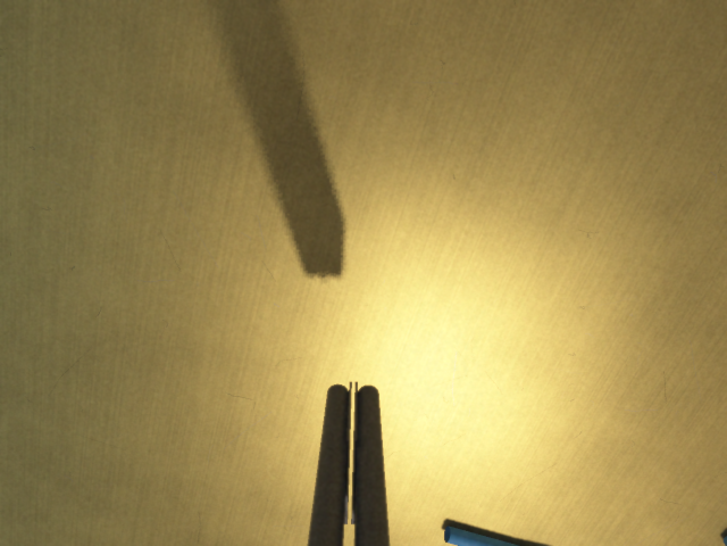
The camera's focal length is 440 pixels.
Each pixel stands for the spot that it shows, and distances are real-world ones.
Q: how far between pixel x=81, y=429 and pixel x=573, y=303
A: ~0.172 meters
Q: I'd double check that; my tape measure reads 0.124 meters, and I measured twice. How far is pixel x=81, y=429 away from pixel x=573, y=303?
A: 0.124 meters
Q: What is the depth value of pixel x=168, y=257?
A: ~0.095 meters
